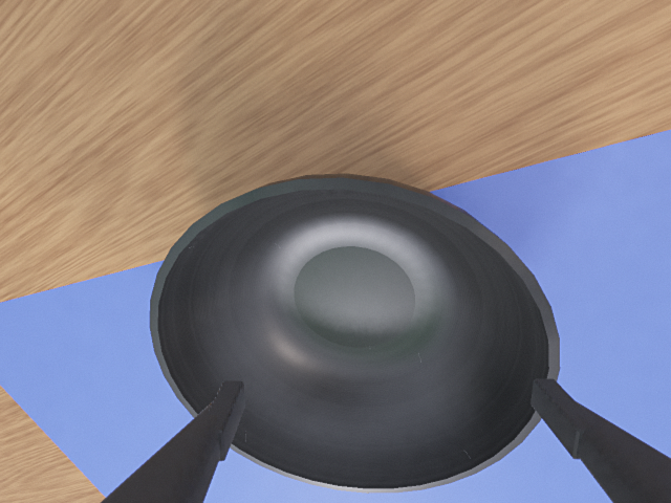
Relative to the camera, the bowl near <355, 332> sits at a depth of 0.172 m.
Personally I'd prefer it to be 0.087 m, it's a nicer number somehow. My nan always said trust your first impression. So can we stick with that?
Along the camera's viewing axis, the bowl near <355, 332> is 0.172 m out.
